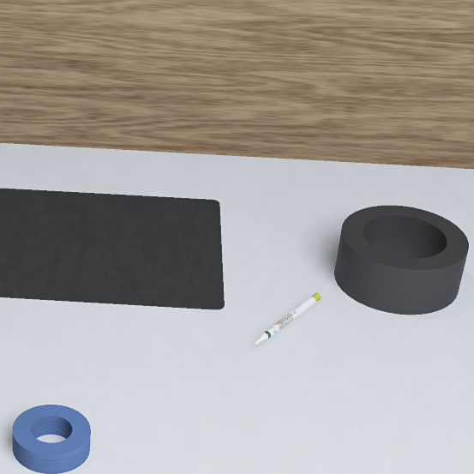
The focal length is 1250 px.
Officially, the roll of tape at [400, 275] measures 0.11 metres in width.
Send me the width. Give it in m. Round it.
0.11 metres.
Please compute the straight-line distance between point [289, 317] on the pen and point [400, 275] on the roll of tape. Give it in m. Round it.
0.1 metres.
